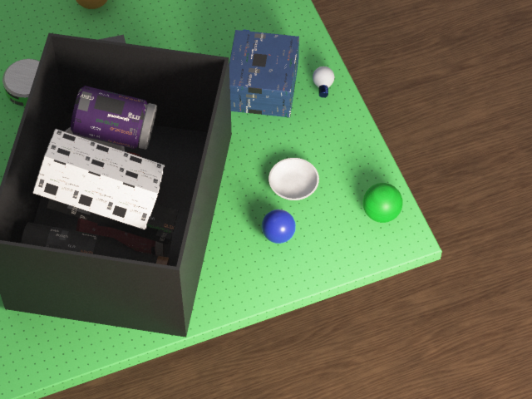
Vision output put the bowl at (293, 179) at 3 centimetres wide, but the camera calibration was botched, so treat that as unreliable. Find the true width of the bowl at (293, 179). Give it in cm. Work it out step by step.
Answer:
Depth ≈ 252.0 cm
Endpoints: (268, 179), (318, 179)
Size in pixels = 318 - 268 = 50 px
Focal length ≈ 1480 px
Actual size = depth · size in pixels / focal length = 252.0 · 50 / 1480 = 8.5 cm
